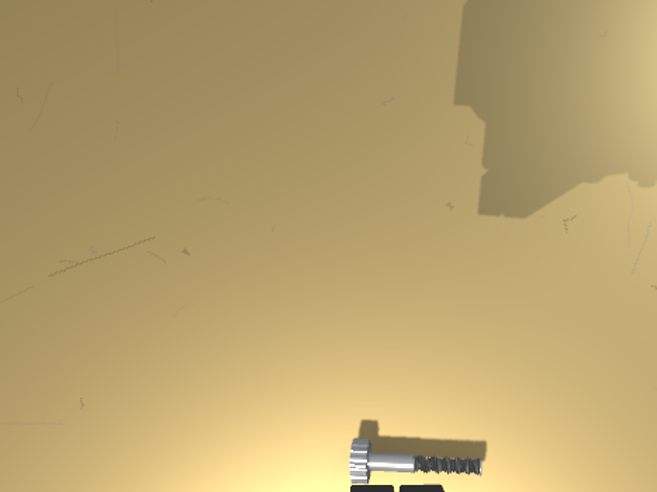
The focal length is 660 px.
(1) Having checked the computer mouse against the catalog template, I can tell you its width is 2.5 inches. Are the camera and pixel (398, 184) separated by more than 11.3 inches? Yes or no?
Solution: no
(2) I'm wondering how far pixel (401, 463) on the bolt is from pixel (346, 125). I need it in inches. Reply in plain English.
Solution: The straight-line distance between pixel (401, 463) on the bolt and pixel (346, 125) is 4.8 inches.
